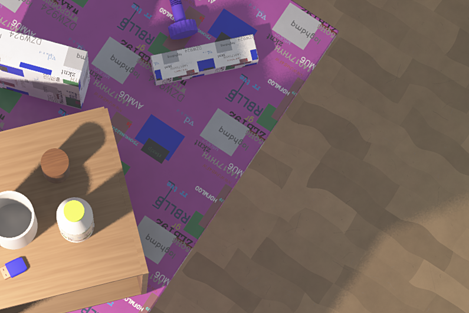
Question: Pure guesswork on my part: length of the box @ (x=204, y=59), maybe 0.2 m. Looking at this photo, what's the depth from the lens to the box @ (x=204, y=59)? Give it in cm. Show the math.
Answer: Physical span ~ 17.7 cm
Opposite edges: (153, 70), (255, 48)
Apparent span = sqrt((255 - 153)**2 + (70 - 48)**2) = 104 px
Focal length ~ 1820 px
Distance from the camera = focal length * physical span / apparent span = 1820 * 17.7 / 104 = 309.8 cm
